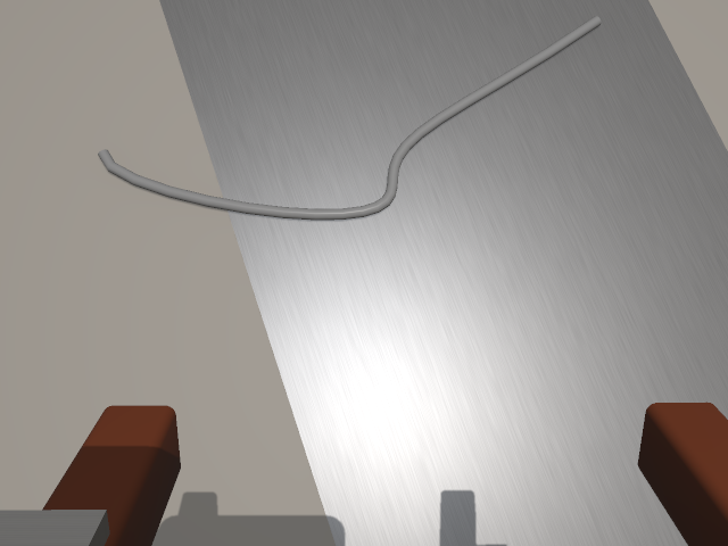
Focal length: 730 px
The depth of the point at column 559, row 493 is 32.6 centimetres.
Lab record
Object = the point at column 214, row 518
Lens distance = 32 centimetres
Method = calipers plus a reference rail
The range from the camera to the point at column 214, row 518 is 32 centimetres.
